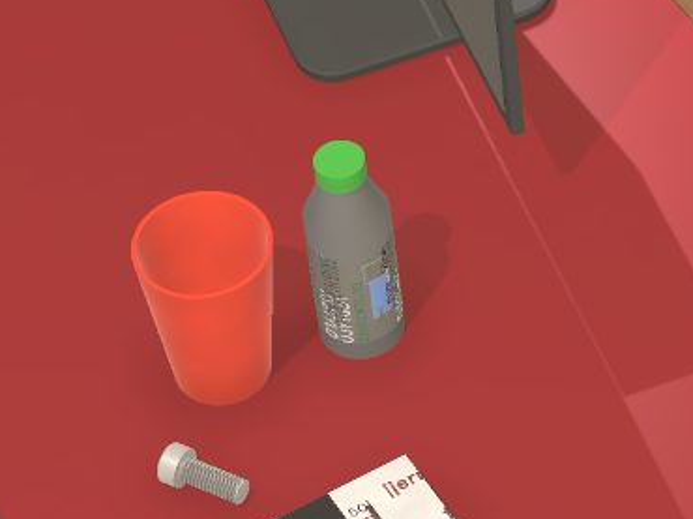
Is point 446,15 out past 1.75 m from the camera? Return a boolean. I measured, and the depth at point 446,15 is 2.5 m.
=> true
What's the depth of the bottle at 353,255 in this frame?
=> 2.32 m
